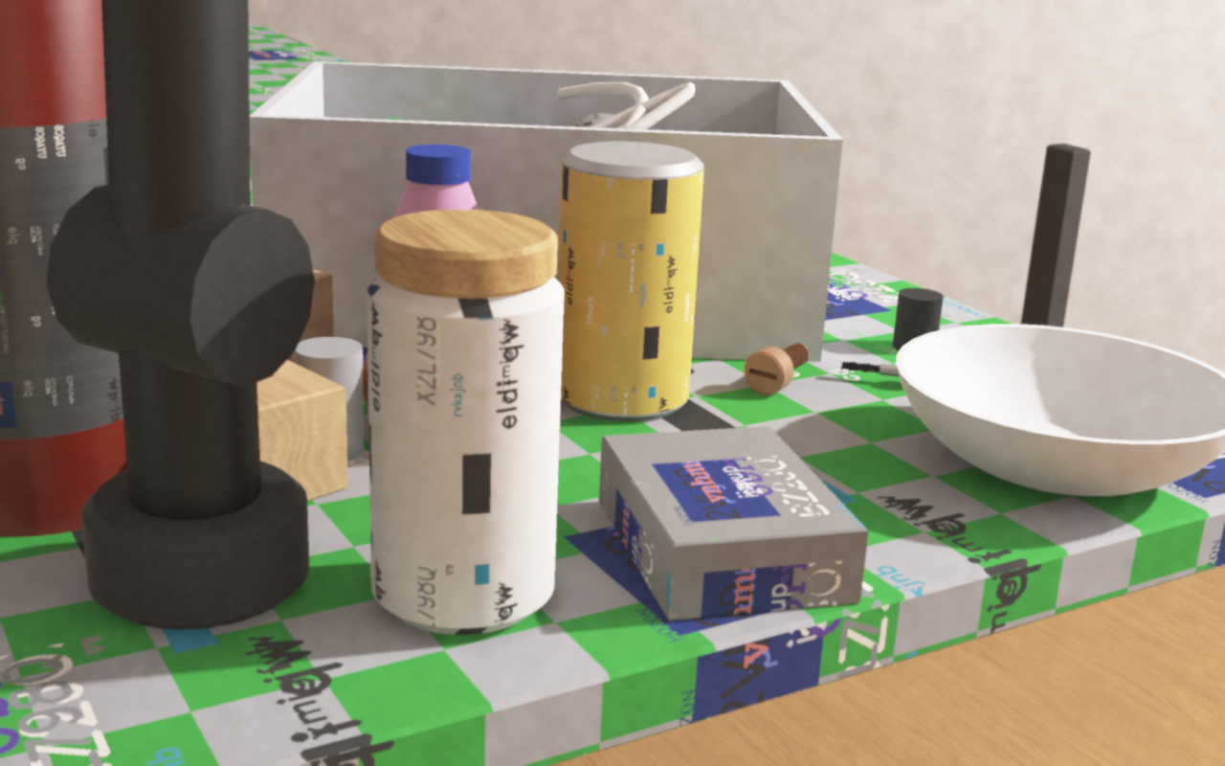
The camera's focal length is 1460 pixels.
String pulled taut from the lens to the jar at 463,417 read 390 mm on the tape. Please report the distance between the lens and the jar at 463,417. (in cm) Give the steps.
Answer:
Distance from the camera ≈ 39.0 cm (as stated)
Answer: 39.0 cm
